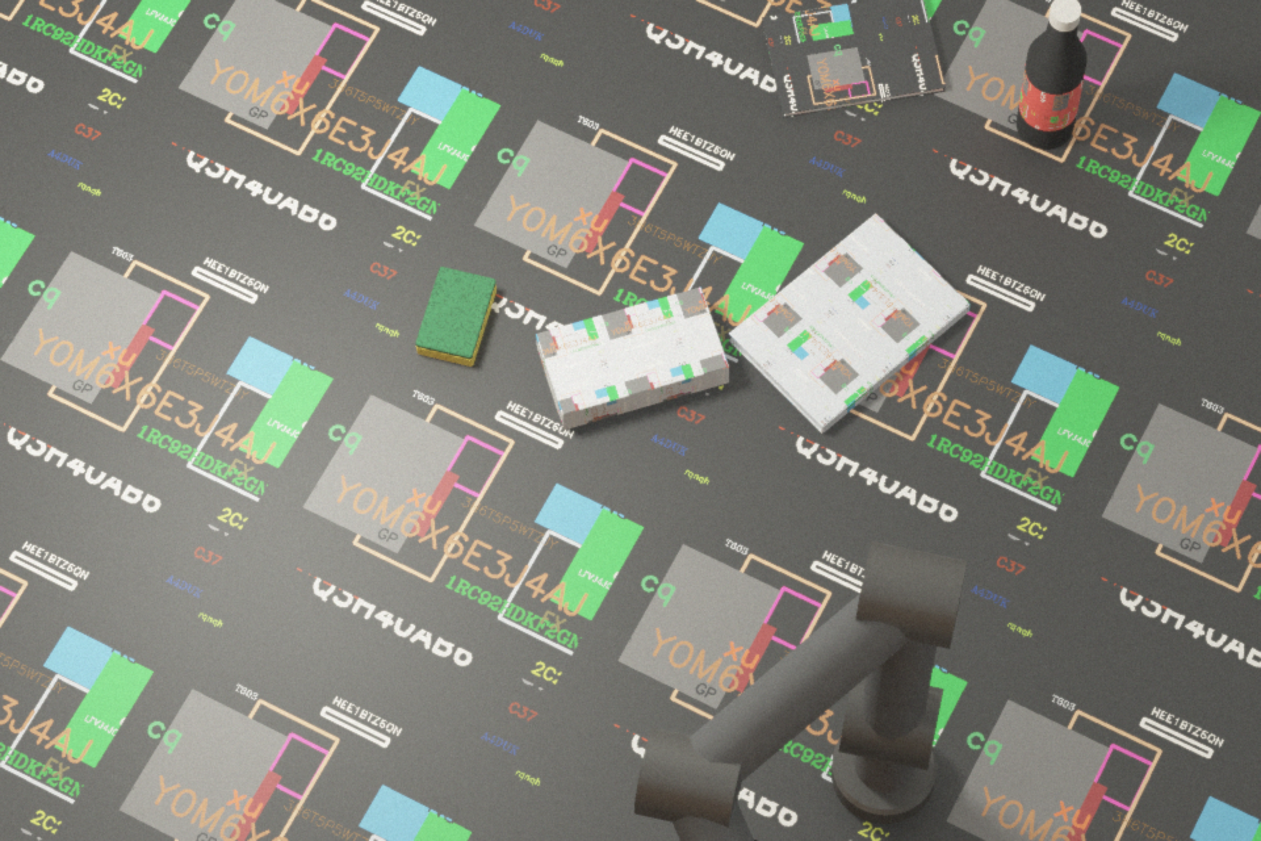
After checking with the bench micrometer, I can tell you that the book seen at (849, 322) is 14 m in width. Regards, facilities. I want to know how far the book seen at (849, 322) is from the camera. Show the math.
14 m can't be right, so I'll go by the picture.
True size ≈ 14.2 cm
Opposite edges: (806, 270), (893, 374)
Size in pixels = √((893 - 806)² + (374 - 270)²) = 136 px
Focal length ≈ 3590 px
Distance from the camera = focal length · true size / size in pixels = 3590 · 14.2 / 136 = 374.8 cm
